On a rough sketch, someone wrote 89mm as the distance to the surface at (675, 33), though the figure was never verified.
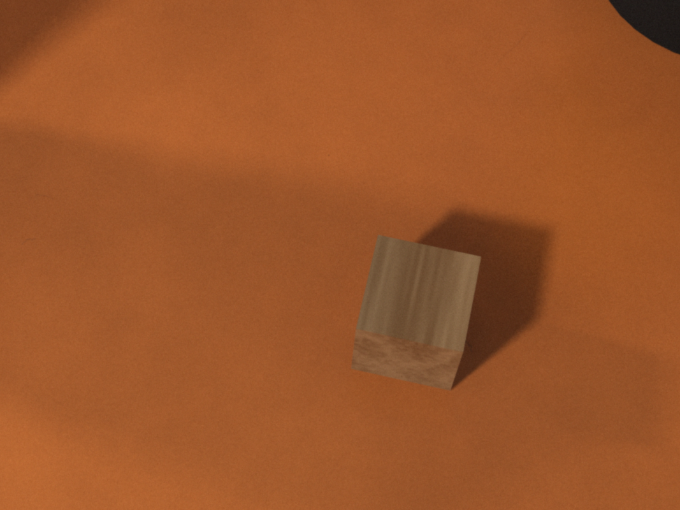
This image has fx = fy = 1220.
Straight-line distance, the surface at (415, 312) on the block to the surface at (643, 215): 83mm.
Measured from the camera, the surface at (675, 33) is 354mm away.
